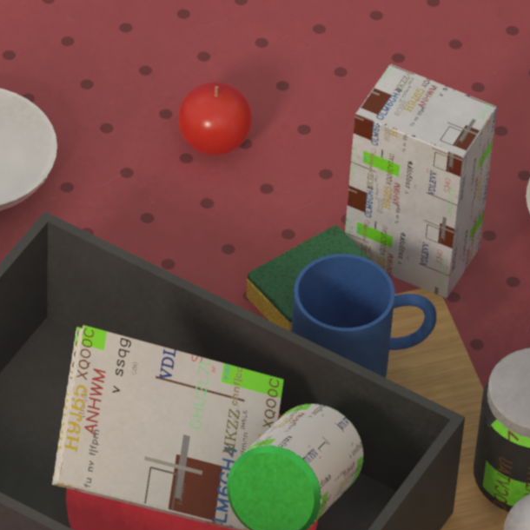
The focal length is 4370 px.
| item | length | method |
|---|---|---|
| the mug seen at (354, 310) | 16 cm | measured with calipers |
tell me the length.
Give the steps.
Physical size: about 16.0 cm (from the question)
Answer: 16.0 cm
